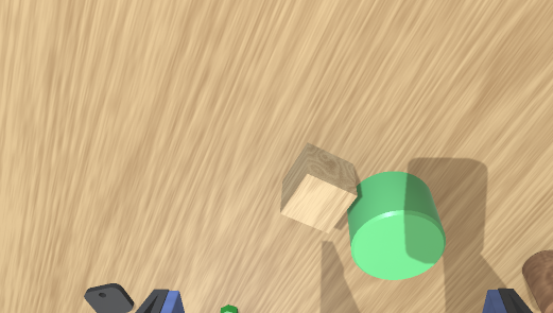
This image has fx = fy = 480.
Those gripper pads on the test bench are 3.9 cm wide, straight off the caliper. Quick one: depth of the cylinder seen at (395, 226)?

20.6 cm

